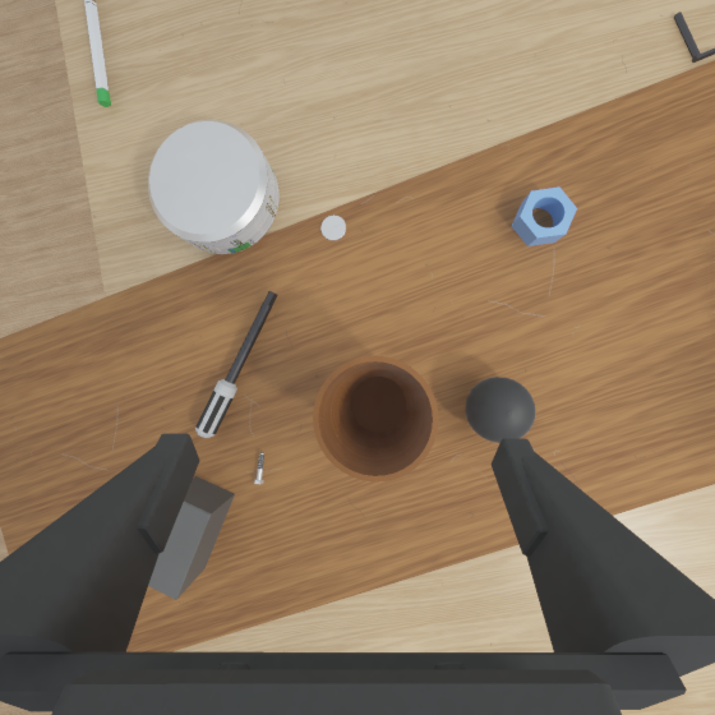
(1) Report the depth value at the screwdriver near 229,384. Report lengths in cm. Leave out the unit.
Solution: 25.9
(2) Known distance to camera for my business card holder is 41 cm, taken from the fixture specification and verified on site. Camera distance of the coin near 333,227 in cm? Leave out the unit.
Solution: 26.7
